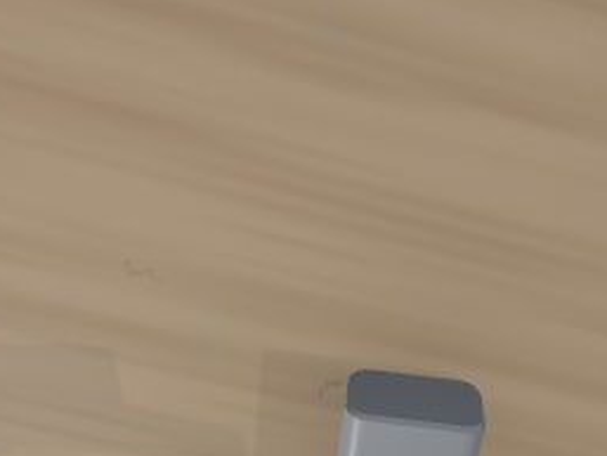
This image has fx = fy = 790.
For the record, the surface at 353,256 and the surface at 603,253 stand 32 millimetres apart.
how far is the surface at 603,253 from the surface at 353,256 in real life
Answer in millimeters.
32 millimetres

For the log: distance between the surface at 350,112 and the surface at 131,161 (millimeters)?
Approximately 28 millimetres

